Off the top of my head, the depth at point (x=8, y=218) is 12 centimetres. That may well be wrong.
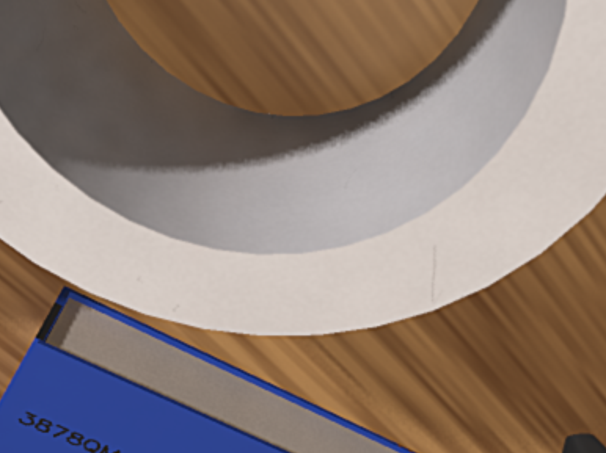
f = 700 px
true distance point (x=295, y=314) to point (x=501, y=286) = 7 centimetres
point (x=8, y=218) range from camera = 11 centimetres
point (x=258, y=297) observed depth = 11 centimetres
